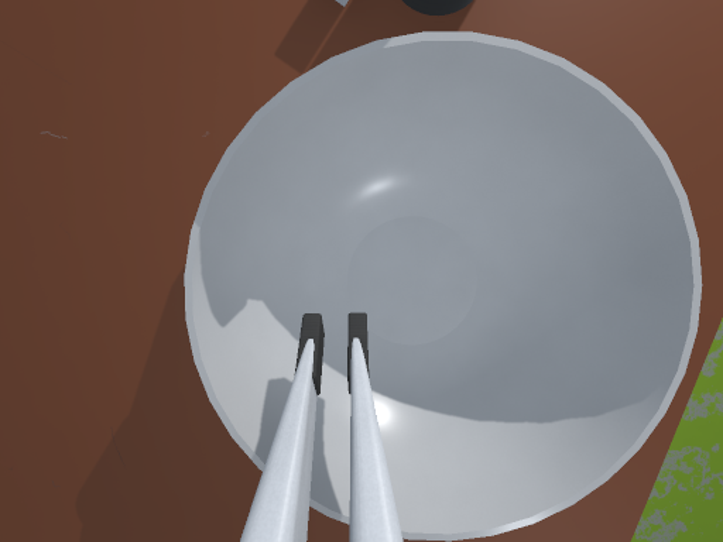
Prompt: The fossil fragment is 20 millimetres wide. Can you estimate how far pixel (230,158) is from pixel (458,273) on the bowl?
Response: 135 millimetres.

